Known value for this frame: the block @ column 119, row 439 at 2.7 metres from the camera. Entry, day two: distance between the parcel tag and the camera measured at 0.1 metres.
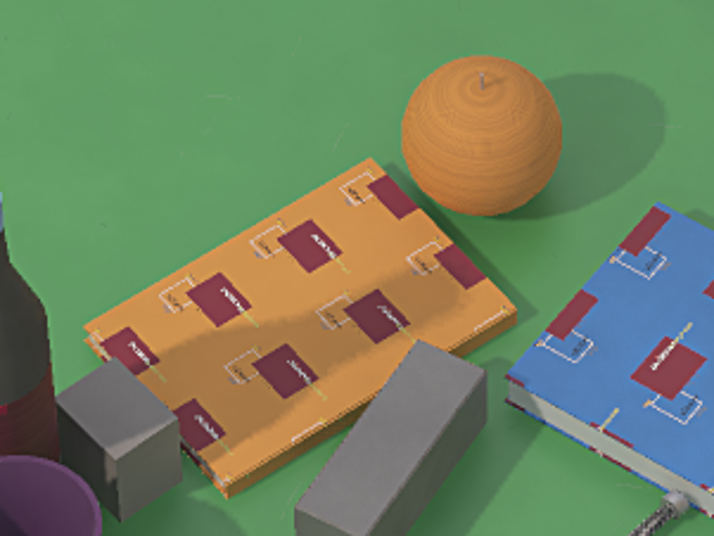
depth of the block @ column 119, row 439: 2.7 metres.
